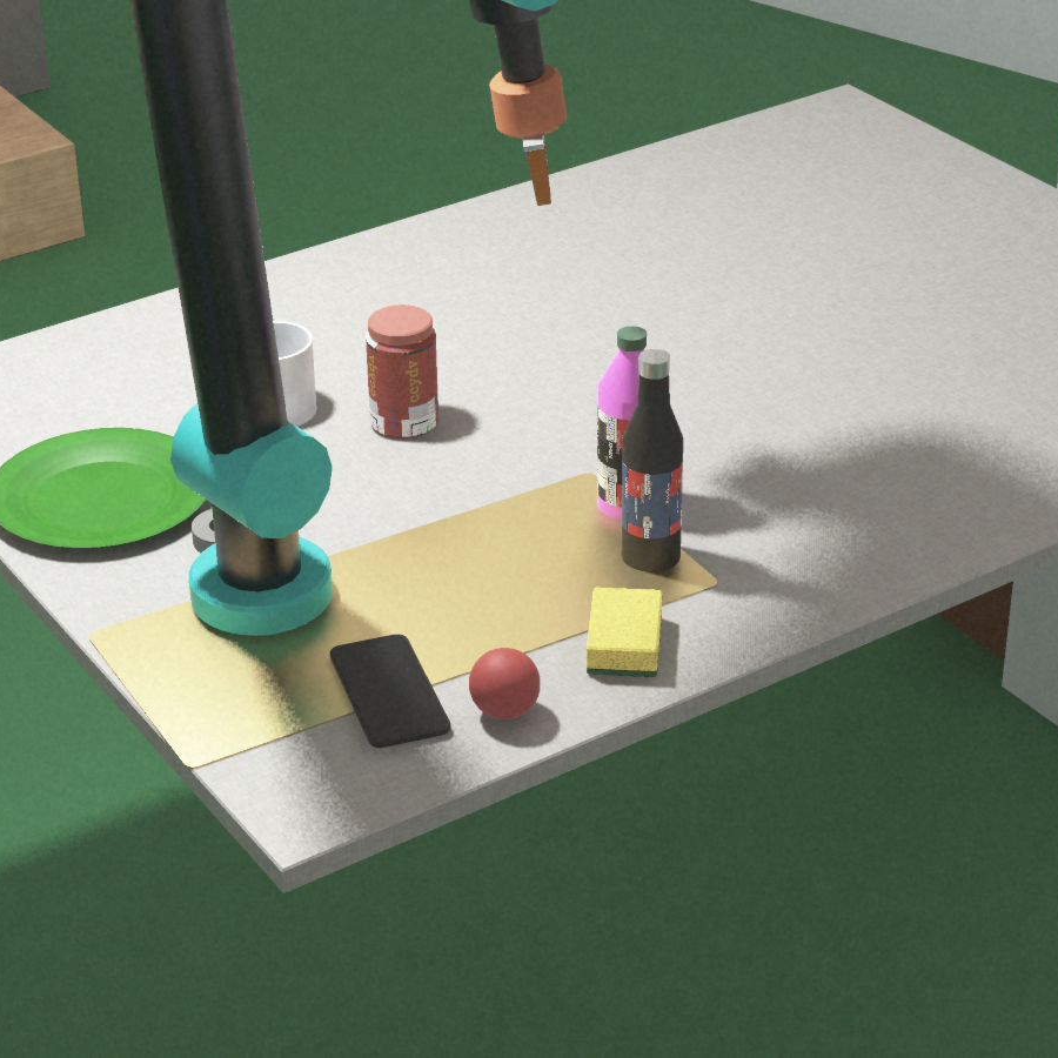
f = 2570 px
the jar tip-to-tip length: 14 cm.
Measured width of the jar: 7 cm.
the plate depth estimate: 260 cm.
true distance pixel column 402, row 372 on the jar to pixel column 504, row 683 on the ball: 50 cm.
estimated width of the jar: 7 cm.
